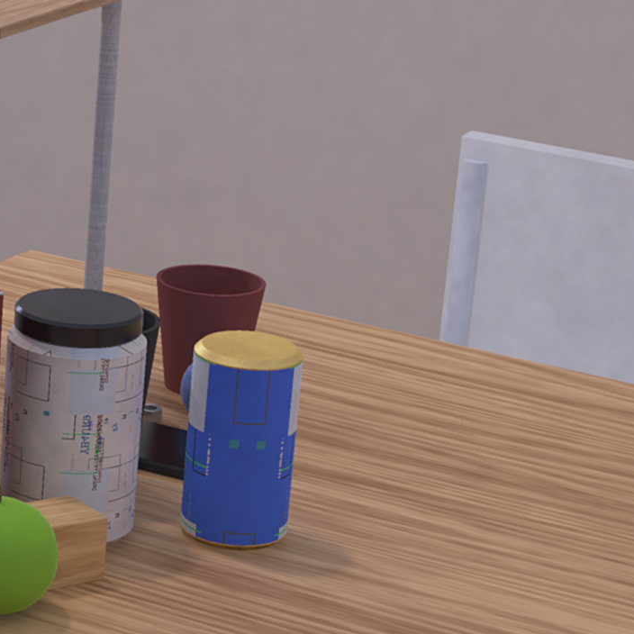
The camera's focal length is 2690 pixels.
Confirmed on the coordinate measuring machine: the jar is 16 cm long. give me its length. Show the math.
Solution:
Actual size ≈ 16.0 cm (given)
There's nothing to calculate: the length is 16.0 cm.
